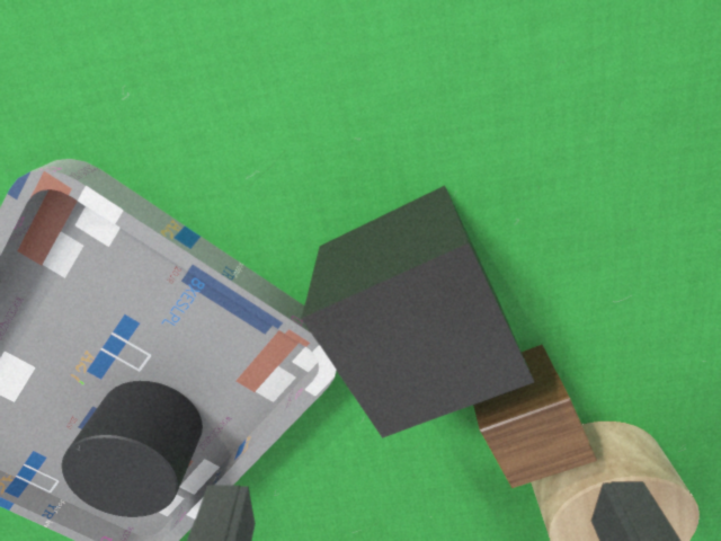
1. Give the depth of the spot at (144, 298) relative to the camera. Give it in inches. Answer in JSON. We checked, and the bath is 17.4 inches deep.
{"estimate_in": 6.7}
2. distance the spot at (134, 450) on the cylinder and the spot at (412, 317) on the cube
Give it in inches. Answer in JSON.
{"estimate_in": 4.2}
